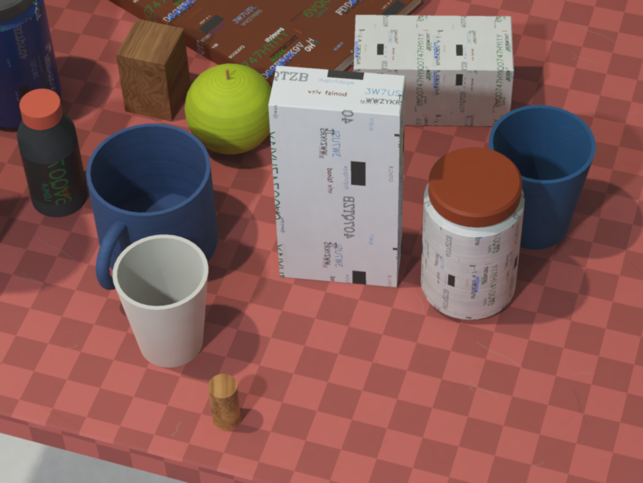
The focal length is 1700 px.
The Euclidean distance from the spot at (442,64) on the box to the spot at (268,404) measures 31 cm.
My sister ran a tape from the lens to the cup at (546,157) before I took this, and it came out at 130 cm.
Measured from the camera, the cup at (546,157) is 130 cm away.
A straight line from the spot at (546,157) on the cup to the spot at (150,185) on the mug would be 31 cm long.
